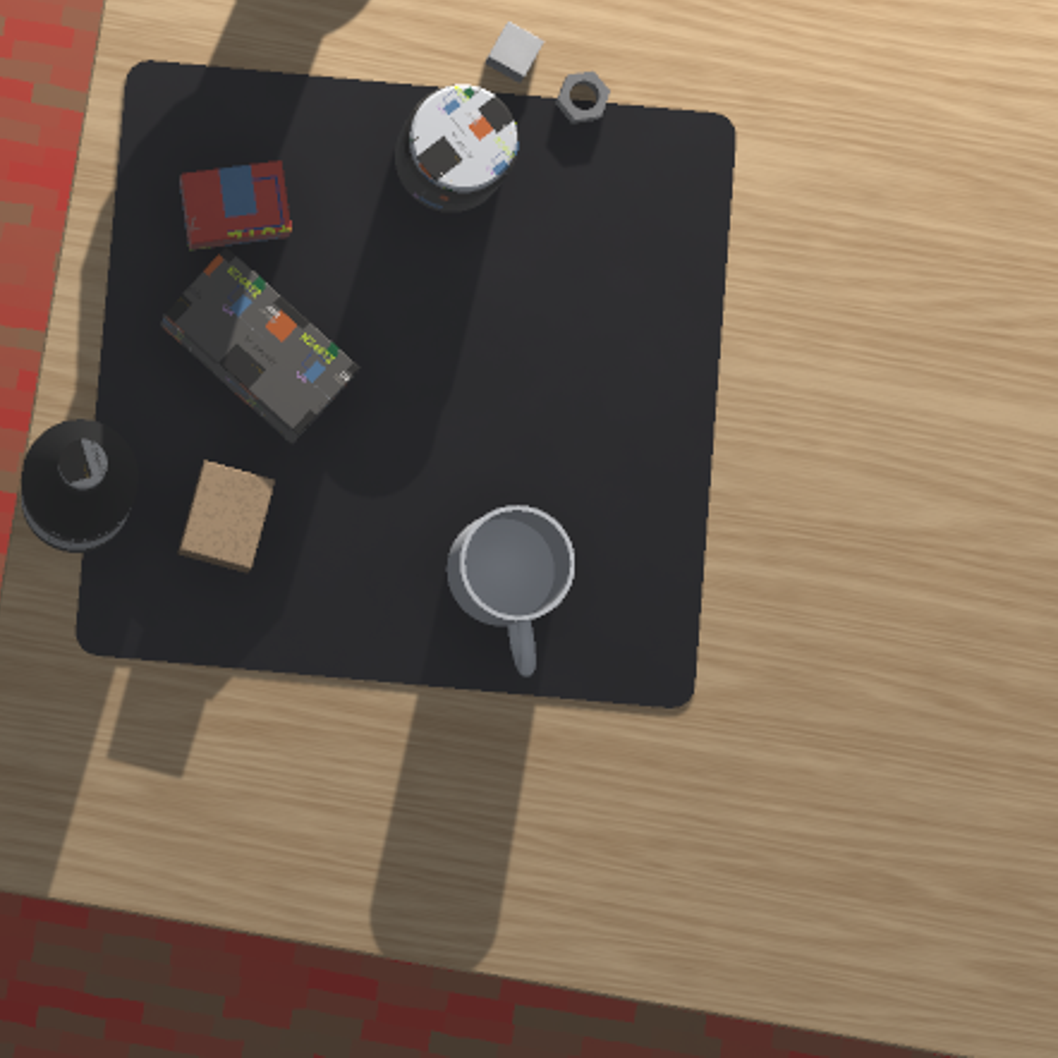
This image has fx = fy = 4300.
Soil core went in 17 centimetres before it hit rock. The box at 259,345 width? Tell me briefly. Around 7 centimetres across.
